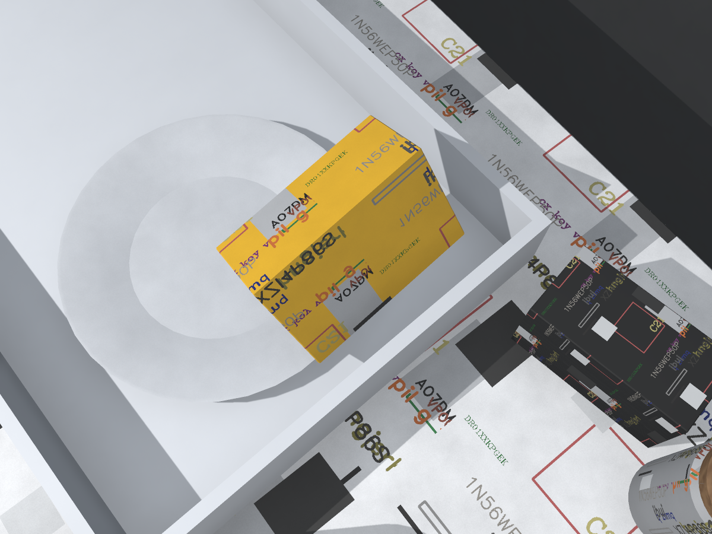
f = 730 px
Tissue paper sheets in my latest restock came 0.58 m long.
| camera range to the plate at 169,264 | 0.63 m |
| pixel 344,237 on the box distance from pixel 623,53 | 0.74 m |
